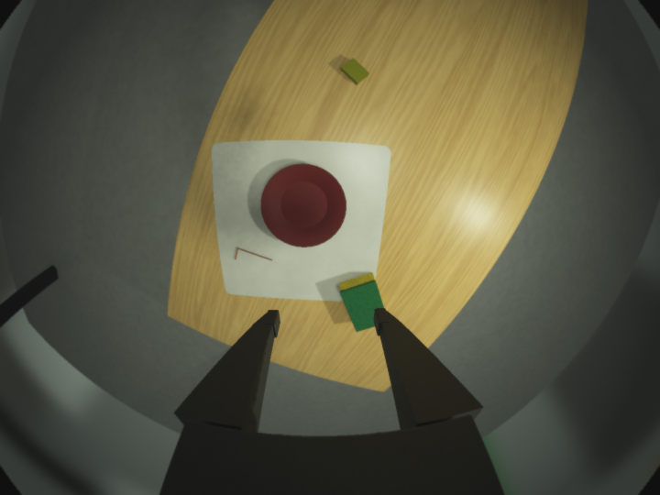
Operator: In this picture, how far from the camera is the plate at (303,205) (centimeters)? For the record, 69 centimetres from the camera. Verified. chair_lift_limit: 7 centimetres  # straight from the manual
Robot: 69 centimeters
